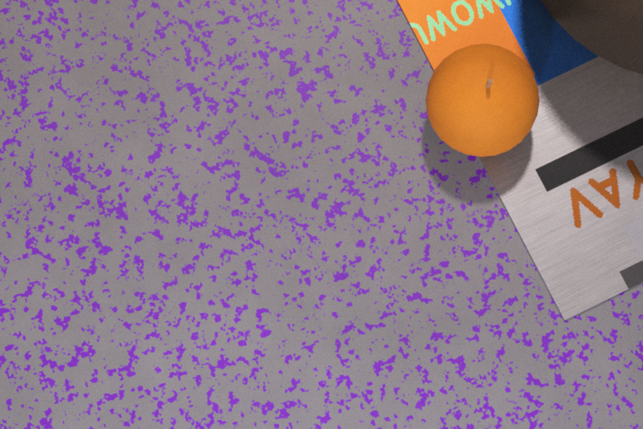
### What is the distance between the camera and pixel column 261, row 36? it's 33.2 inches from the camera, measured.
33.2 inches.

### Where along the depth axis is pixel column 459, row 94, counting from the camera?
30.6 inches.

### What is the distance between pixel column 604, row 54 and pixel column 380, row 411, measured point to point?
9.5 inches.

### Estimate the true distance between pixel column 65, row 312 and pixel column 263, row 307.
4.4 inches.

